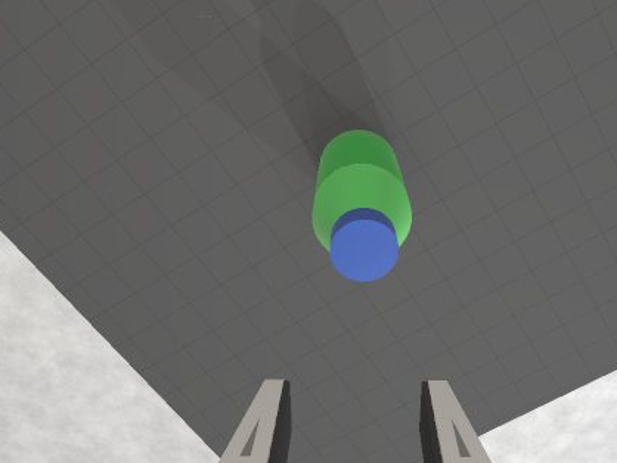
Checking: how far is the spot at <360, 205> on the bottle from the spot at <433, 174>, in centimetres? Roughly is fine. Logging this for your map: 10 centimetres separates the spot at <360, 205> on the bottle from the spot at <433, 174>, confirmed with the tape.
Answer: 10 centimetres
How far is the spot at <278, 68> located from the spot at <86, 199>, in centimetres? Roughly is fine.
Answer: 13 centimetres
